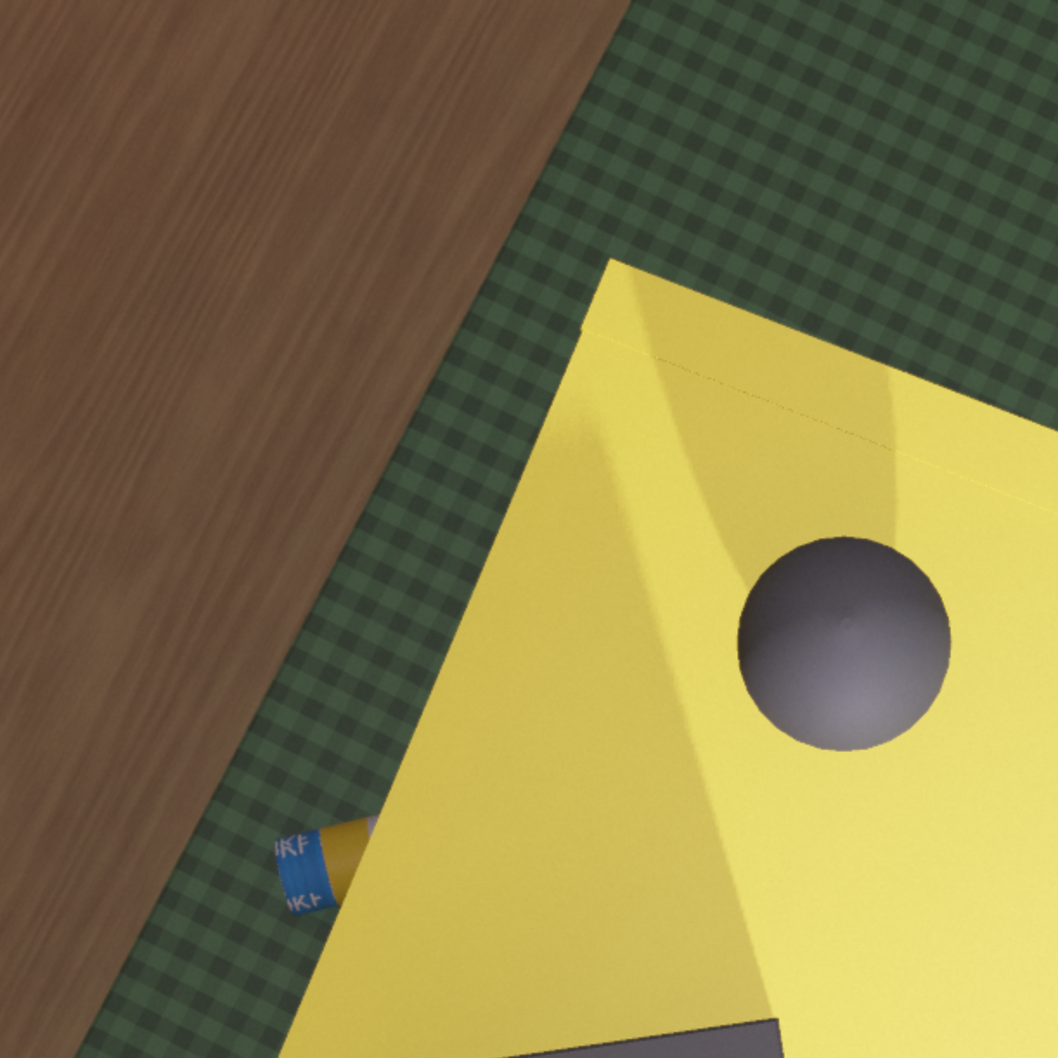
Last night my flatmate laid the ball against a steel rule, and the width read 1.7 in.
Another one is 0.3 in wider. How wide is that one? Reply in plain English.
That comes to 2 in.
